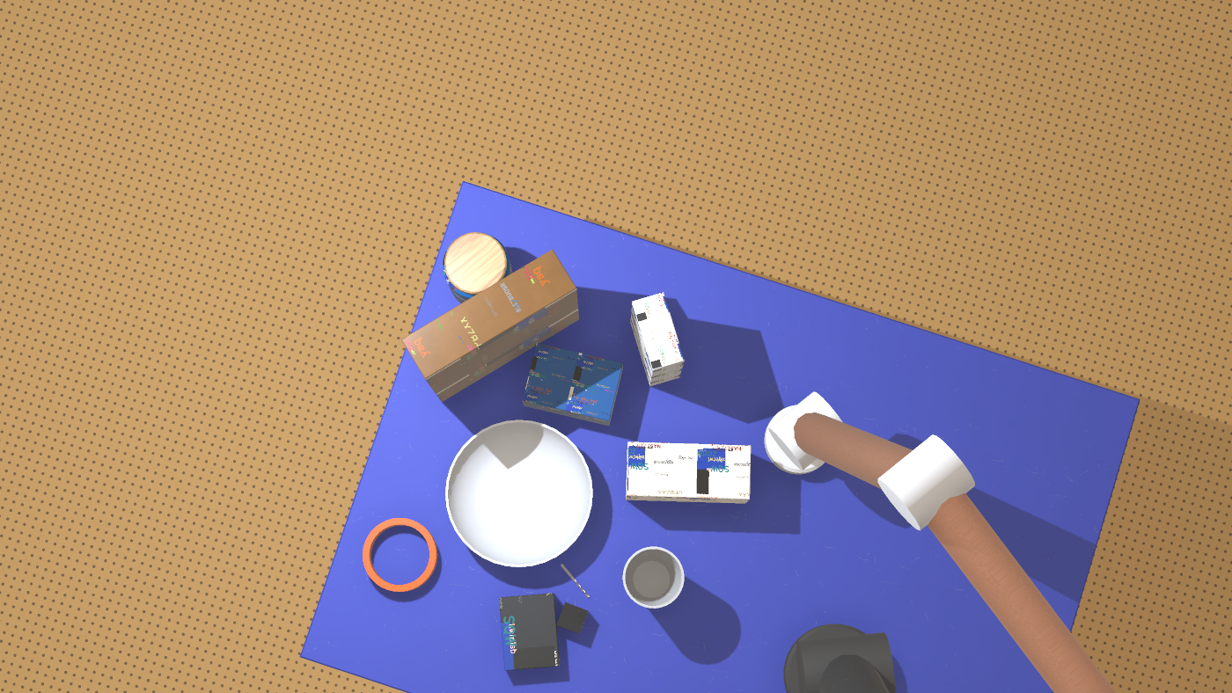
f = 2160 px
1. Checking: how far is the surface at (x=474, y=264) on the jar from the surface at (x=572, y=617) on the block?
0.46 metres
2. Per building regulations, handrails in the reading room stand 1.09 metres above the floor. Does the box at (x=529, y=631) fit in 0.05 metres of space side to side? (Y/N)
N
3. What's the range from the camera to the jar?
2.66 metres
